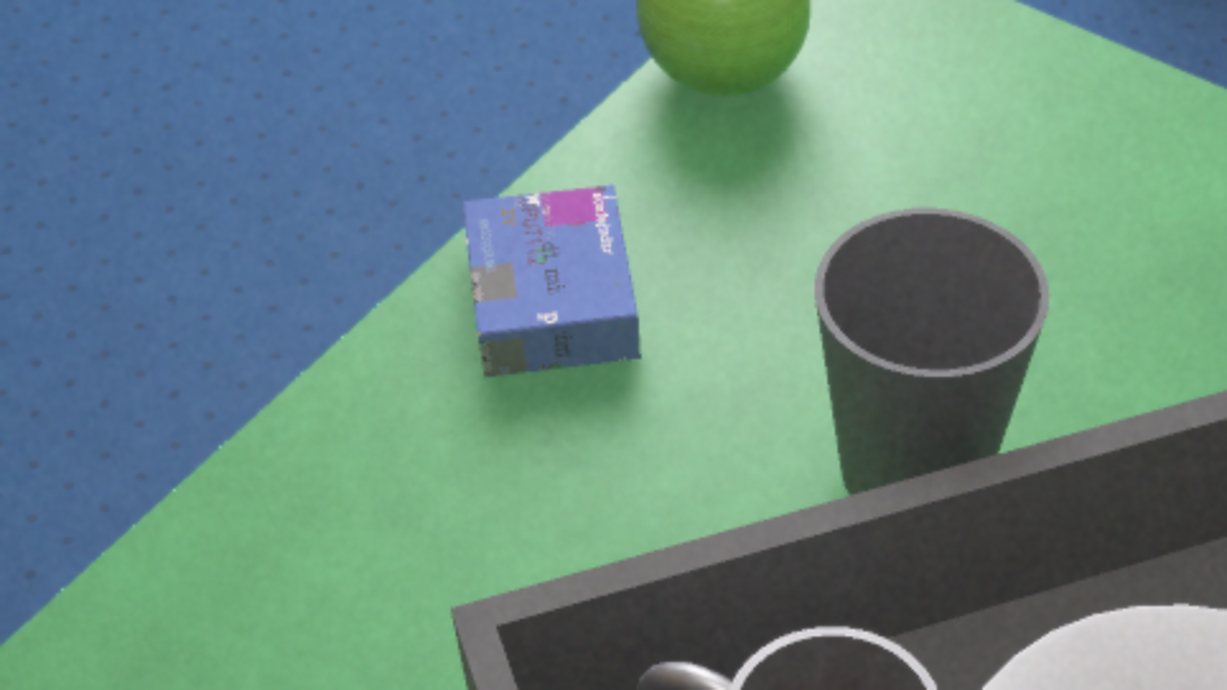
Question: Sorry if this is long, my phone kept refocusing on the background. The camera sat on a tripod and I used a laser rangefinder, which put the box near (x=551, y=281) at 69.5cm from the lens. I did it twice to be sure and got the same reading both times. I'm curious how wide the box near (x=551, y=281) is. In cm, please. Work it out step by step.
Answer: Depth = 69.5 cm (your figure)
Edge pixels: (475, 289), (626, 271)
Size in pixels = sqrt((626 - 475)^2 + (289 - 271)^2) = 152 px
Focal length ≈ 2060 px
Real size = depth * size in pixels / focal length = 69.5 * 152 / 2060 = 5.1 cm
